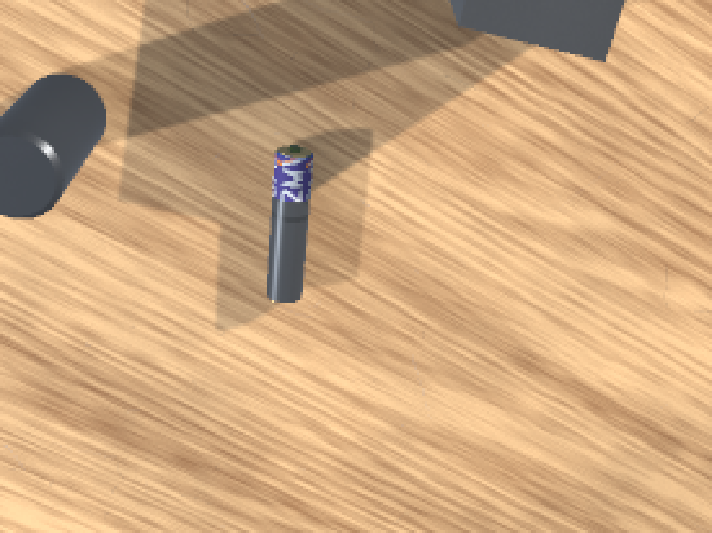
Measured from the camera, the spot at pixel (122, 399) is 35.6 cm away.
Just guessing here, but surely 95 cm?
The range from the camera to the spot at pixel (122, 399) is 35.6 cm.
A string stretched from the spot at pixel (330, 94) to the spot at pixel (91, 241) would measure 8.2 cm.
